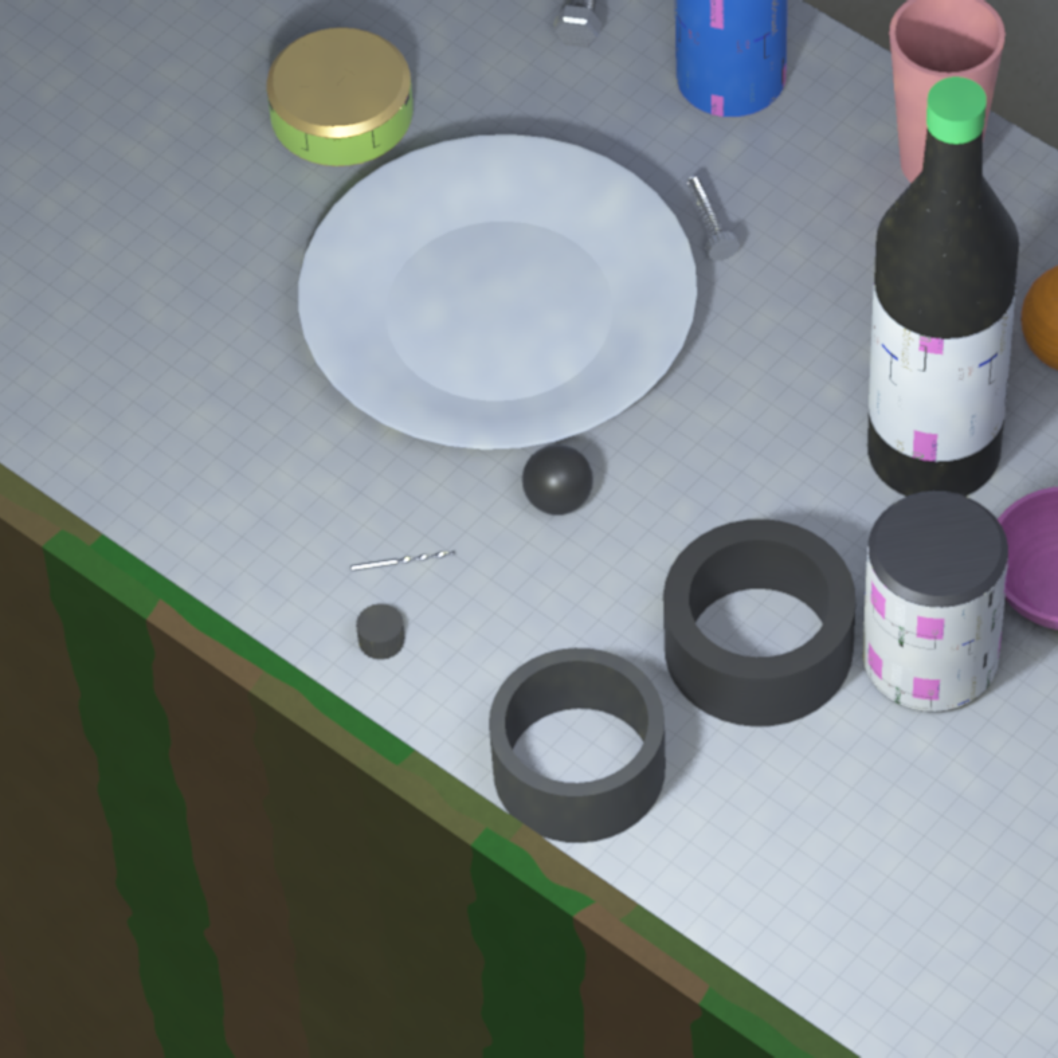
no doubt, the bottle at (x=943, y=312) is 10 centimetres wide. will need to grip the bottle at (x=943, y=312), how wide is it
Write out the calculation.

Physical size = 10.0 cm (from the question)
Answer: 10.0 cm
